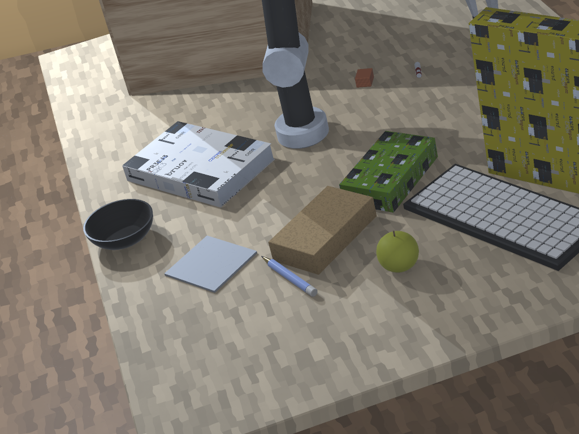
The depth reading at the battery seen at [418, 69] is 2.4 metres.
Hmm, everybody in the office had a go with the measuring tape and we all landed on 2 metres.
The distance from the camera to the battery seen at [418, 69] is 2 metres.
